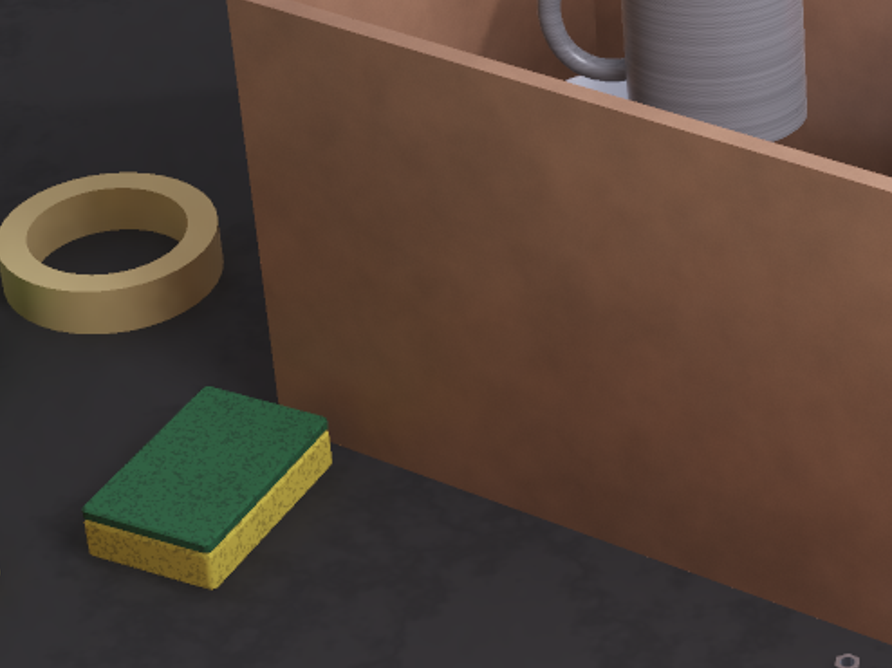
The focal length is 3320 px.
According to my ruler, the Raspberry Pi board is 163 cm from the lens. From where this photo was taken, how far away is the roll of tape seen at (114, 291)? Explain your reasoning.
Physical size ≈ 10.1 cm
Opposite edges: (1, 268), (219, 237)
Size in pixels = √((219 - 1)² + (268 - 237)²) = 220 px
Depth = focal length · physical size / size in pixels = 3320 · 10.1 / 220 = 152.4 cm
